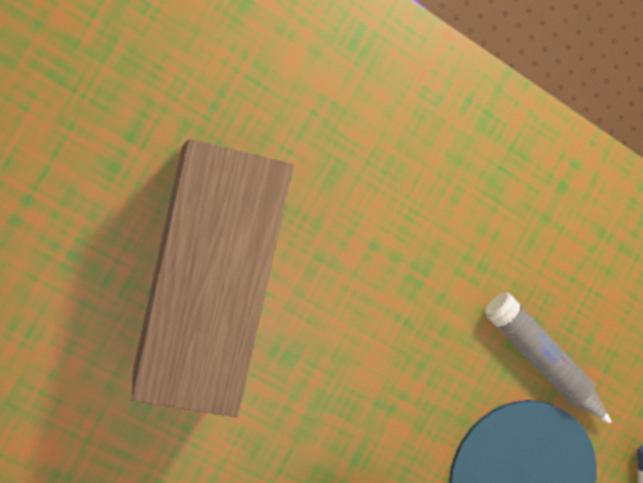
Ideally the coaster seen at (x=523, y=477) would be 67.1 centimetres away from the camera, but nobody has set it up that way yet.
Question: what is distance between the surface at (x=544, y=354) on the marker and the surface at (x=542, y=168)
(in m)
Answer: 0.105m

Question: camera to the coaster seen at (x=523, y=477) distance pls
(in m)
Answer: Roughly 0.464m.

